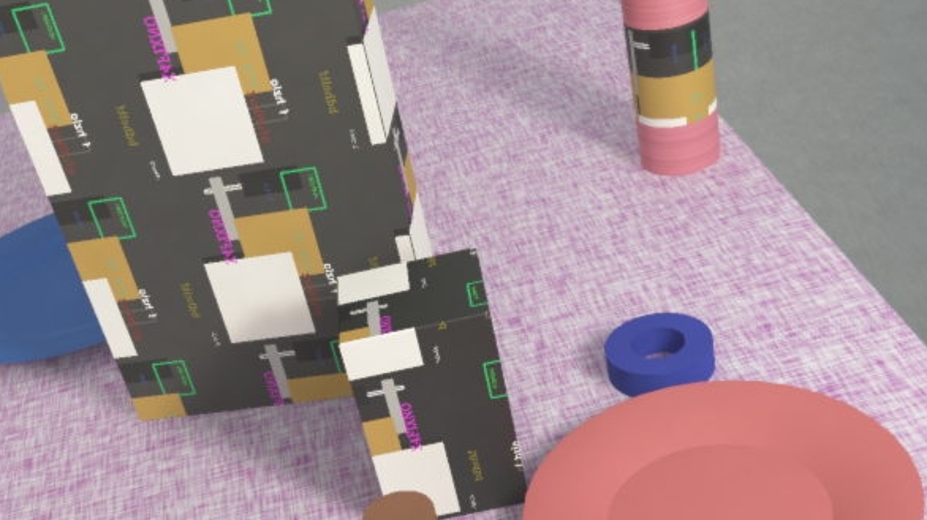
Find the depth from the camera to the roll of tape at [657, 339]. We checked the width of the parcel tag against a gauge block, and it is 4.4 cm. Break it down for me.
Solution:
Physical size: about 6.3 cm
Edges: (607, 363), (712, 340)
Apparent size = sqrt((712 - 607)^2 + (363 - 340)^2) = 107 px
Focal length: about 1330 px
Depth = focal length * physical size / apparent size = 1330 * 6.3 / 107 = 78.3 cm
